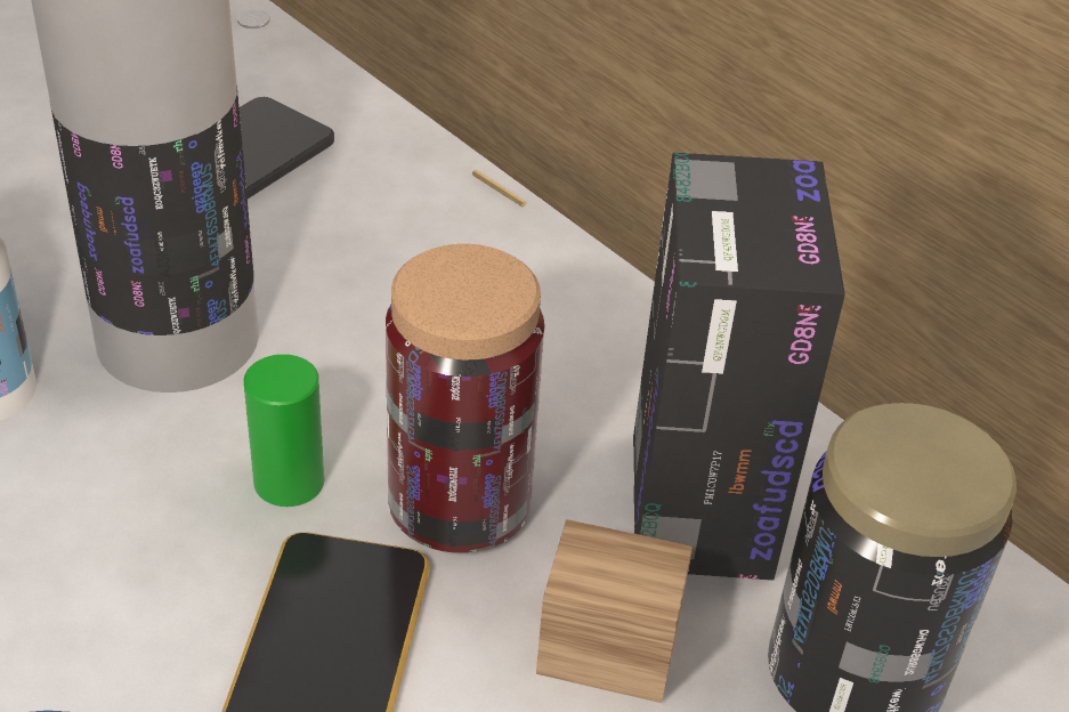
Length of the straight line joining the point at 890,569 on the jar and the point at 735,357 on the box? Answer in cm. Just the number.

10.7

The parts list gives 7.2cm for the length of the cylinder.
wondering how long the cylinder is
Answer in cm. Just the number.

7.2

